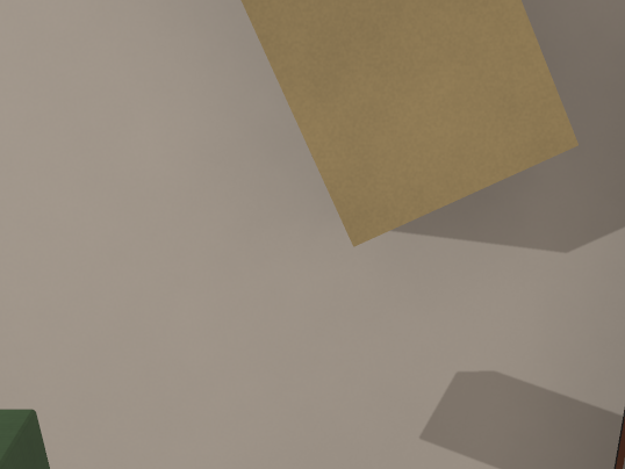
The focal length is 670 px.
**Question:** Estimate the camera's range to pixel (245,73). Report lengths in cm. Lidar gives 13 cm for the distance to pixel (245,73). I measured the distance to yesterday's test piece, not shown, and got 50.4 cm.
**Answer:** 13 cm.

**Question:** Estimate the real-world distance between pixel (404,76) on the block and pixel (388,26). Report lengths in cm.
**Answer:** 0.8 cm.

